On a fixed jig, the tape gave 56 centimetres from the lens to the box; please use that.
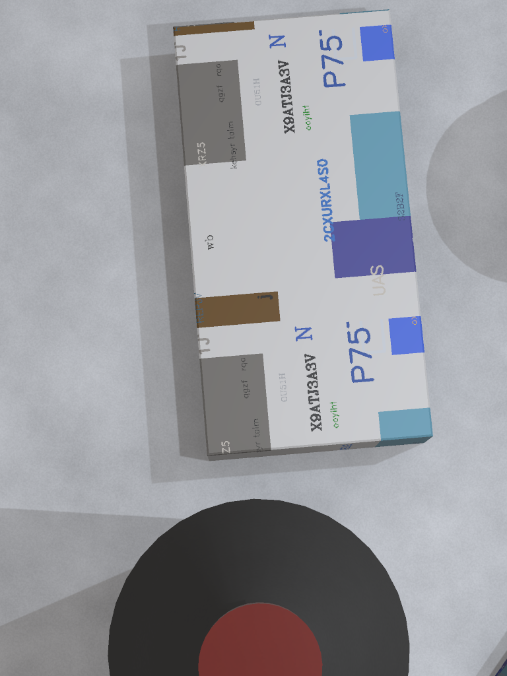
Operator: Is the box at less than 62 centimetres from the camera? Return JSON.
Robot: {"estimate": true}
